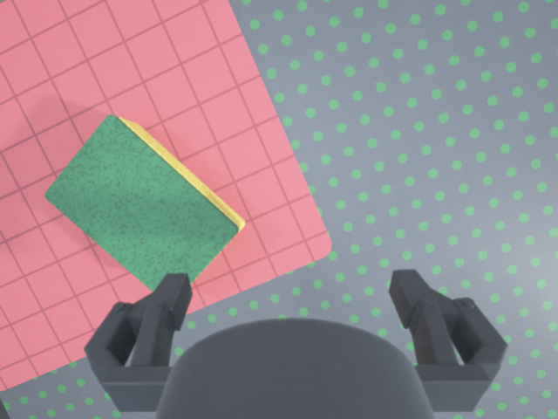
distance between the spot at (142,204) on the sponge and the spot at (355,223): 143 mm.
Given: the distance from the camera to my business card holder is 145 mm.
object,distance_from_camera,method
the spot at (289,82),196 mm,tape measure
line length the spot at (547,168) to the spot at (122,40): 306 mm.
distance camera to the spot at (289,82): 196 mm.
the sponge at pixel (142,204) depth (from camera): 175 mm.
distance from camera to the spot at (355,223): 205 mm.
